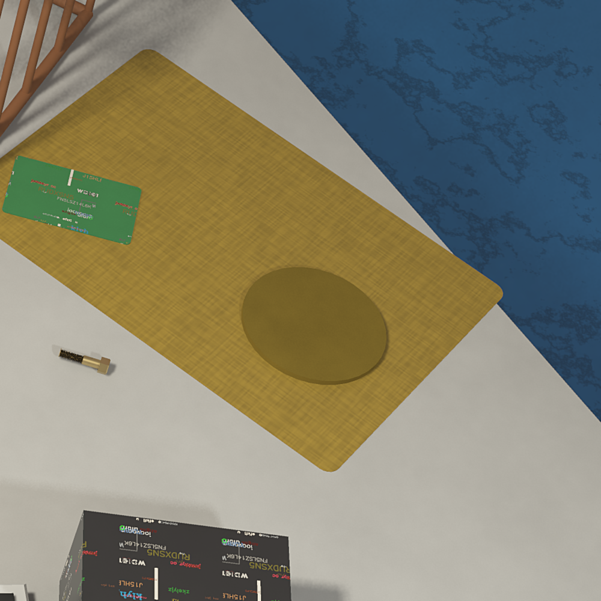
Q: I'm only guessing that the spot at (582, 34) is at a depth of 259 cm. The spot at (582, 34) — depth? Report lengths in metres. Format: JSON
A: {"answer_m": 3.15}
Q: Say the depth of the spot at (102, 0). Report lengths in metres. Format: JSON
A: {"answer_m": 1.78}
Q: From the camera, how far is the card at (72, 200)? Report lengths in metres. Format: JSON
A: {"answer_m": 1.64}
